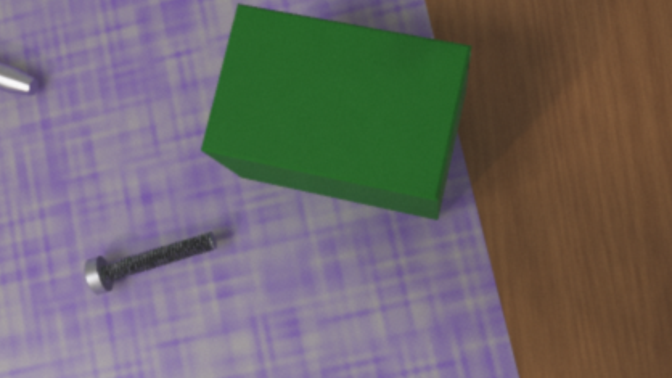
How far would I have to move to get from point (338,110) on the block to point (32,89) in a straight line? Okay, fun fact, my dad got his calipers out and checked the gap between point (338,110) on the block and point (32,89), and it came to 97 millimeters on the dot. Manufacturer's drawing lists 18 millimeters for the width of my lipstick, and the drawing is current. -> A string stretched from point (338,110) on the block to point (32,89) would measure 97 millimeters.
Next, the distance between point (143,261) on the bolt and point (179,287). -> The 3D distance between point (143,261) on the bolt and point (179,287) comes to 12 millimeters.
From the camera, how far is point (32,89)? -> Seen from the camera, point (32,89) lies at a depth of 225 millimeters.
